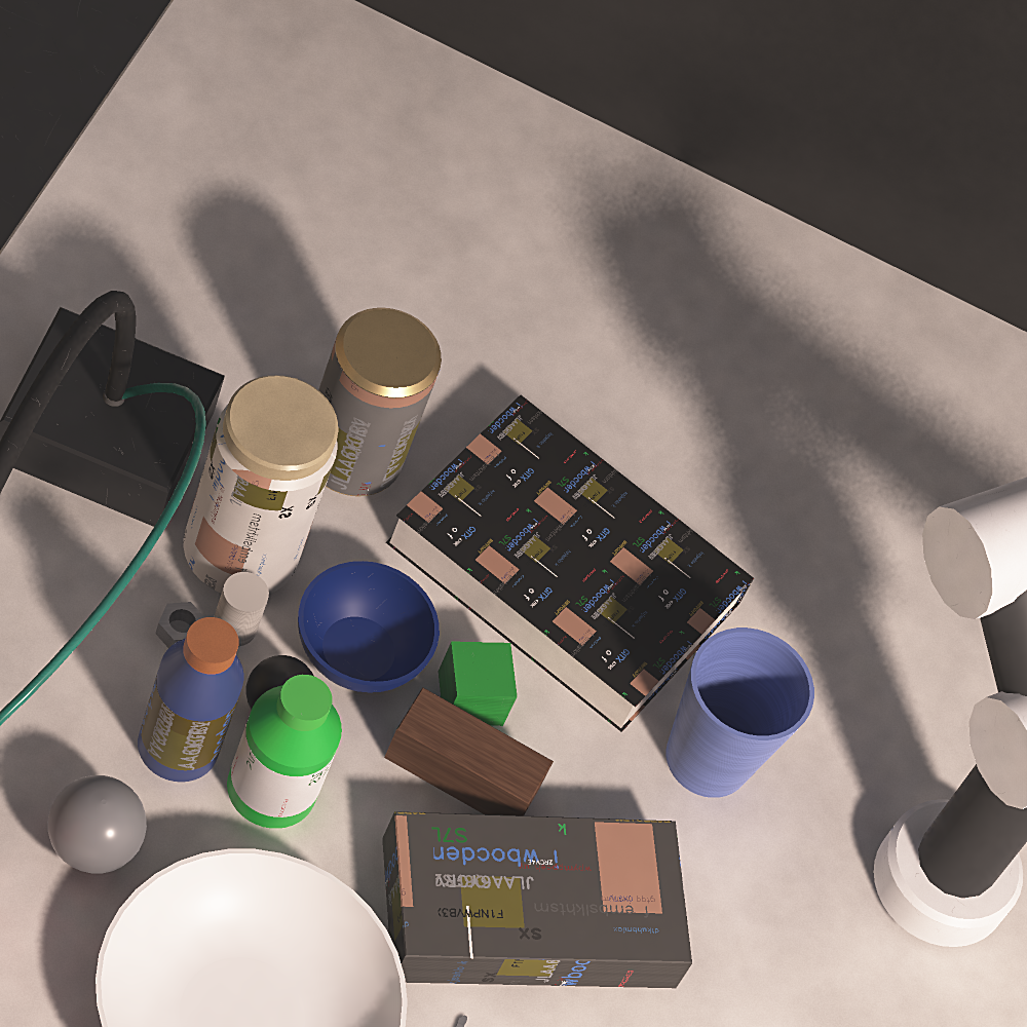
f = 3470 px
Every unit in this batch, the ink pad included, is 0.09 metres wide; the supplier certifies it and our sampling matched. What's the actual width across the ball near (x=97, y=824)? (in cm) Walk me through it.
Distance from the camera ~ 198.6 cm
Edge pixels: (47, 824), (146, 824)
Size in pixels = 146 - 47 = 99 px
Real size = distance from the camera * size in pixels / focal length = 198.6 * 99 / 3470 = 5.7 cm
